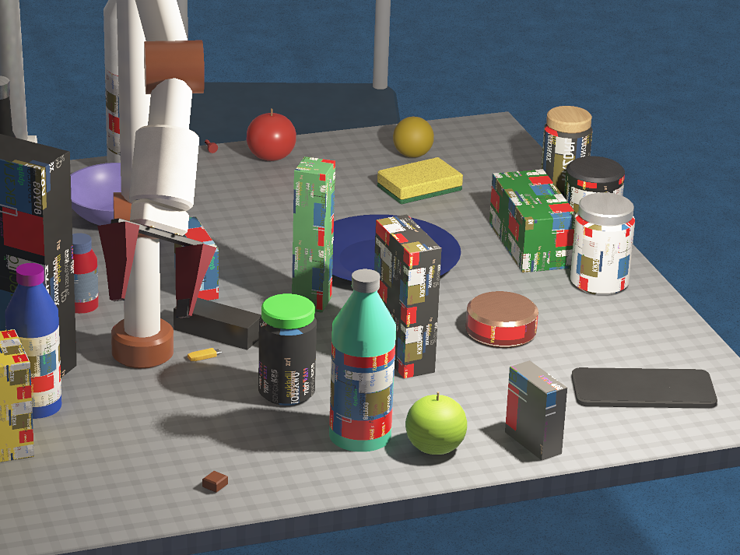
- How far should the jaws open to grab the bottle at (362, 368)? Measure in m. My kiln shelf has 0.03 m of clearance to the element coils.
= 0.07
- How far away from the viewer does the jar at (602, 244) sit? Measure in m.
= 2.82
